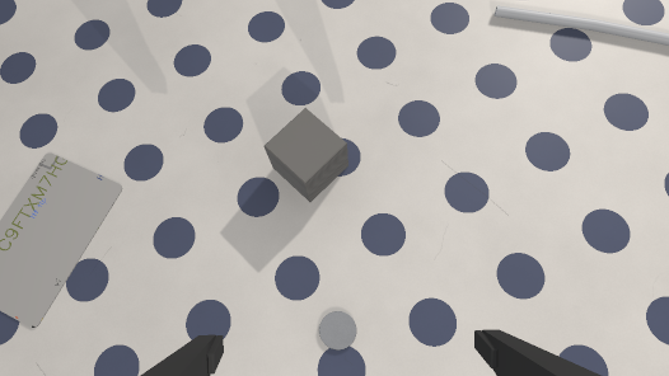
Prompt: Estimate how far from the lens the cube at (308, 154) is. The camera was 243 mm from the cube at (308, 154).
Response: 243 mm.

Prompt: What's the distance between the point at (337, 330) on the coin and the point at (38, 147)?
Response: Approximately 204 mm.

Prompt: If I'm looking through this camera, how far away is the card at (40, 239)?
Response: Approximately 265 mm.

